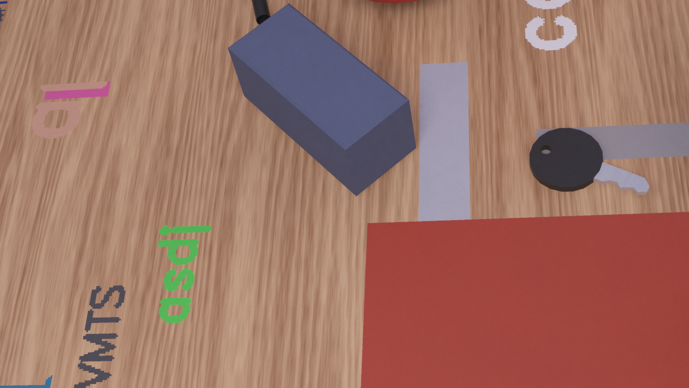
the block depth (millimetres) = 414
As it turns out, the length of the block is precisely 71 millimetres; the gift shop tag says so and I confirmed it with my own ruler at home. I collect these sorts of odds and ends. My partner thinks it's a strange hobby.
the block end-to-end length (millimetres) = 71
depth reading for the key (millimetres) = 399
